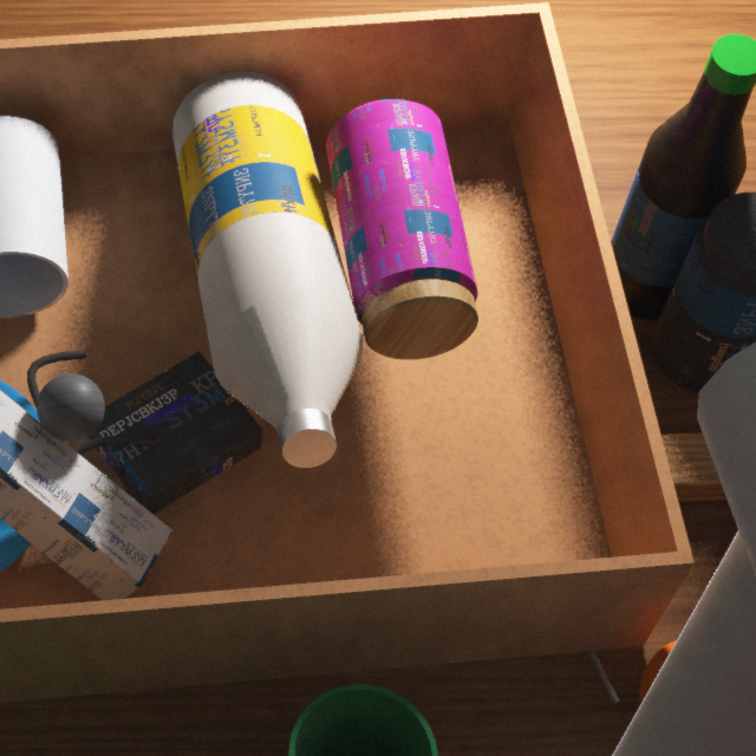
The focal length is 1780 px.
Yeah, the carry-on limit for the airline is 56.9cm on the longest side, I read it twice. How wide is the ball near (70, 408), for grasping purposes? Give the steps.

Depth ≈ 103.0 cm
Endpoints: (47, 430), (94, 384)
Size in the image = sqrt((94 - 47)^2 + (430 - 384)^2) = 66 px
Physical size = depth * size in the image / focal length = 103.0 * 66 / 1780 = 3.8 cm
